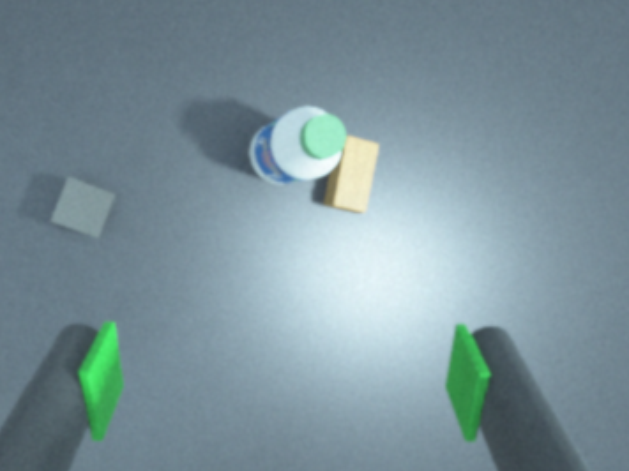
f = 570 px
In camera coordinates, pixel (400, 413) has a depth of 54.6 cm.
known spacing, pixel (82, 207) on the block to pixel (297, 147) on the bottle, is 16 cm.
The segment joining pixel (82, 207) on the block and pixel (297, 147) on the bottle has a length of 16 cm.
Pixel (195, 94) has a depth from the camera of 46.6 cm.
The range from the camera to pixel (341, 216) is 51.3 cm.
